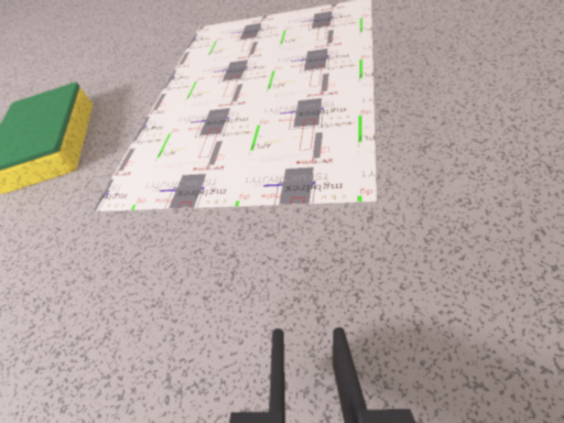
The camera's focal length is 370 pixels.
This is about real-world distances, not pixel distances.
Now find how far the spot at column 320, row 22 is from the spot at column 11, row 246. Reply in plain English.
The distance is about 0.358 m.
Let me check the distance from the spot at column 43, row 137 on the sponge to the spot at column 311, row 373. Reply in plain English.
They're about 0.293 m apart.
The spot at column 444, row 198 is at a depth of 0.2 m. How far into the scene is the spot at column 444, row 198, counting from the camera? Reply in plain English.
The depth is 0.2 m.
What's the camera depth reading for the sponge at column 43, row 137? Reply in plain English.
The depth is 0.287 m.
